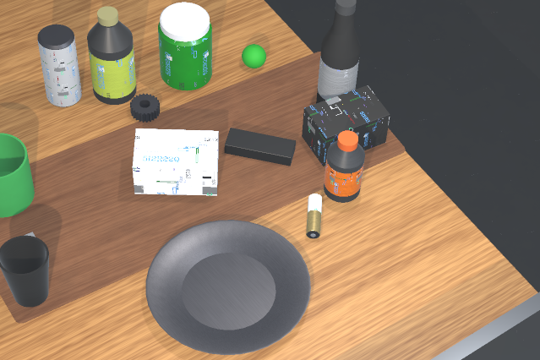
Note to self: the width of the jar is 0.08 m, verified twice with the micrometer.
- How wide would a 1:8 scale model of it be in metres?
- 0.01 m
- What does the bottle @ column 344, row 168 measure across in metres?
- about 0.05 m
